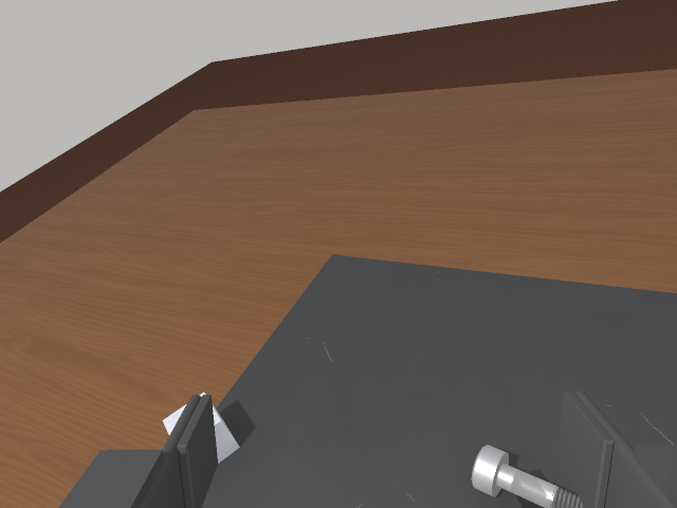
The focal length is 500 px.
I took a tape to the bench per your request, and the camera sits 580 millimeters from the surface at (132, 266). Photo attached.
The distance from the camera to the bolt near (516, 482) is 256 millimeters.
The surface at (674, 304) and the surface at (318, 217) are 337 millimeters apart.
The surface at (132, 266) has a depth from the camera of 580 millimeters.
